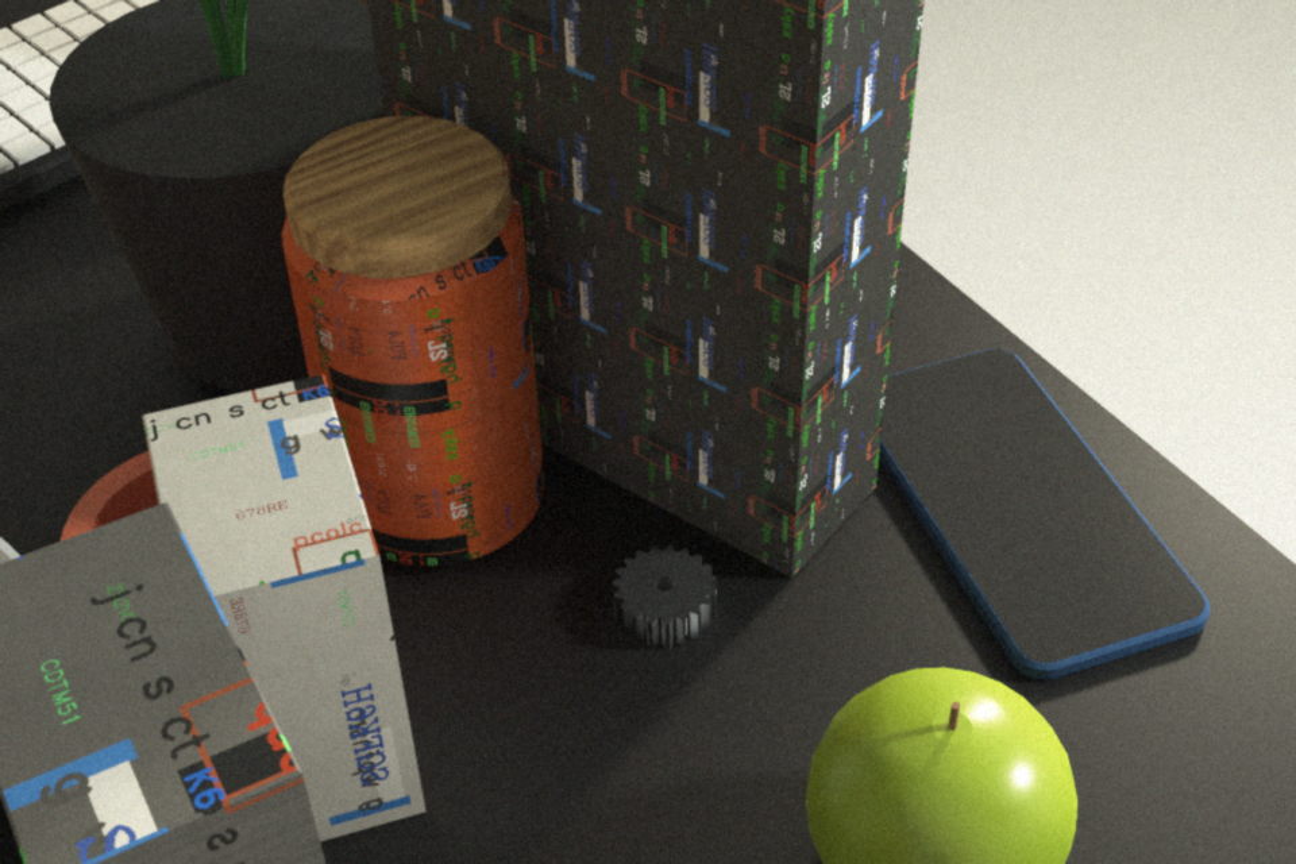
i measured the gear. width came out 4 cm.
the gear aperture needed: 4 cm.
